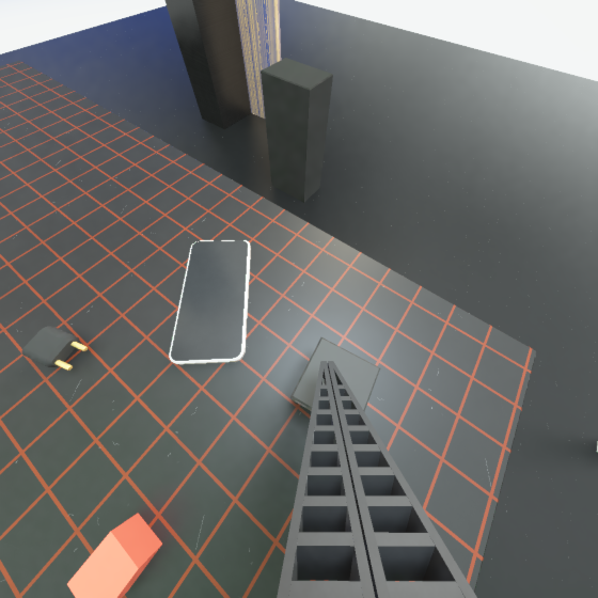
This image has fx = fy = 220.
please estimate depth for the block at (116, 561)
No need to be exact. 14 cm, roughly.
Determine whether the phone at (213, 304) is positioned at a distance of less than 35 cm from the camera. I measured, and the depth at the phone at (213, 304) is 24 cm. Yes.
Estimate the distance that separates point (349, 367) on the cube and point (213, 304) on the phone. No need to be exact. I get 16 cm.
